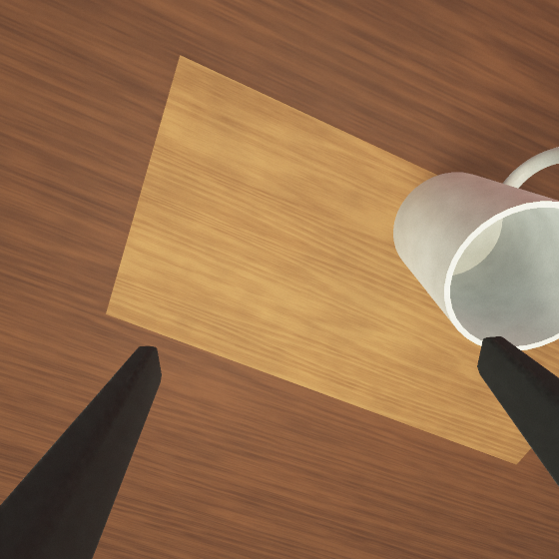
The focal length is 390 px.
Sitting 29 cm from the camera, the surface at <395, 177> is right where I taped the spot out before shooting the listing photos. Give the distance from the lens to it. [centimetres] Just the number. 29
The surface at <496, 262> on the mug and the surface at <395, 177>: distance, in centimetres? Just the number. 9.9
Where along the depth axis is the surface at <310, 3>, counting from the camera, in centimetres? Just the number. 25.2
